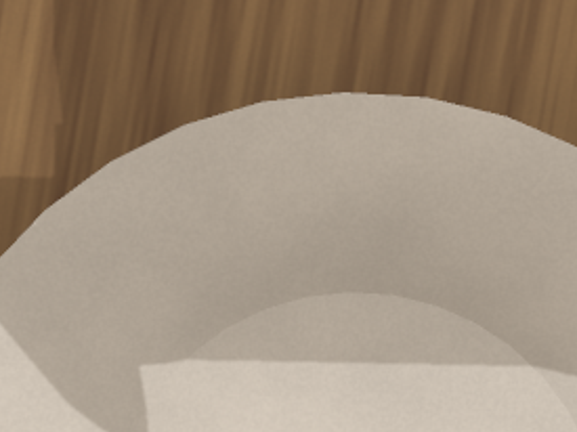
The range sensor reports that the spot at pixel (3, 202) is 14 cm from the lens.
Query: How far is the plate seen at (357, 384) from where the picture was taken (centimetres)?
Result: 13.3
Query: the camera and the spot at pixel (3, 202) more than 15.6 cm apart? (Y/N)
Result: N
